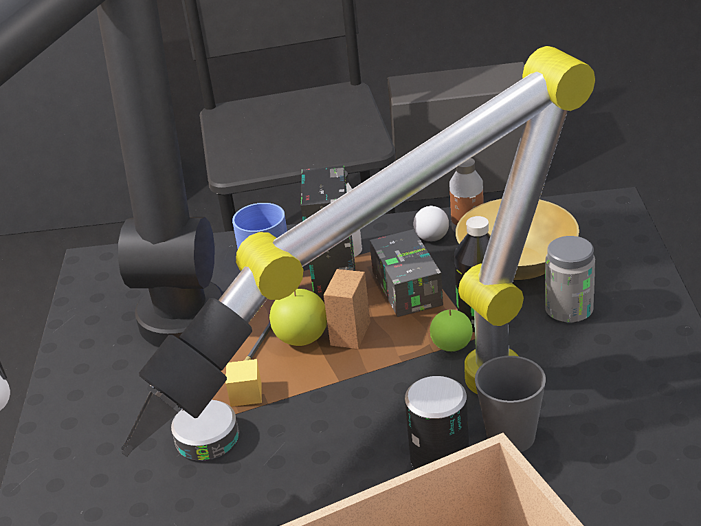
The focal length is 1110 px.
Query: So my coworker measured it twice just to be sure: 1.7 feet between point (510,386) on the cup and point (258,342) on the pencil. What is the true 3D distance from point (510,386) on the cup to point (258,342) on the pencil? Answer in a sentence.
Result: It comes to 1.7 feet.
